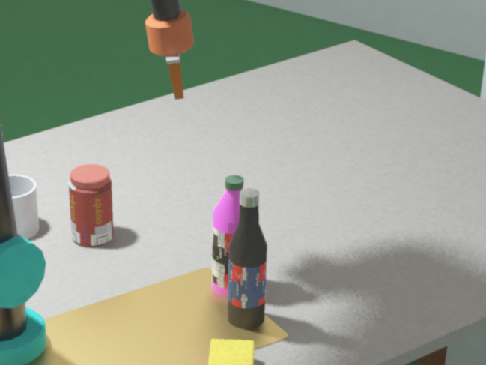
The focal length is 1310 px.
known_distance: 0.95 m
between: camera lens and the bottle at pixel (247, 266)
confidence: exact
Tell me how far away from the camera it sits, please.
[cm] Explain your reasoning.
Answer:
Depth = 95.0 cm (given)
There's nothing to calculate: the depth is 95.0 cm.
